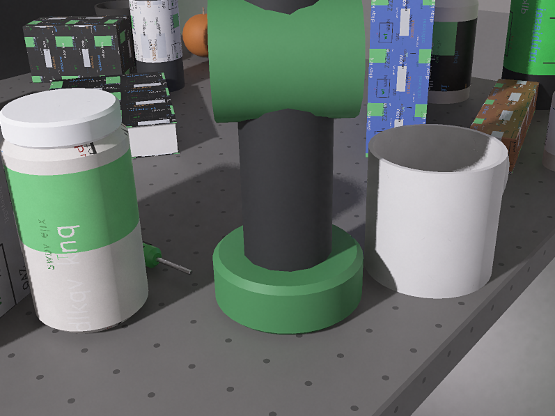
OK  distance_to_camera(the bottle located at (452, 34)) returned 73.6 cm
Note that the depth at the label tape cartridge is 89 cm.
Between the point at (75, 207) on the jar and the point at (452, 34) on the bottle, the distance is 51.5 cm.
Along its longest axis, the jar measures 14.2 cm.
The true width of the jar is 6.7 cm.
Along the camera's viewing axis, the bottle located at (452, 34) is 73.6 cm out.
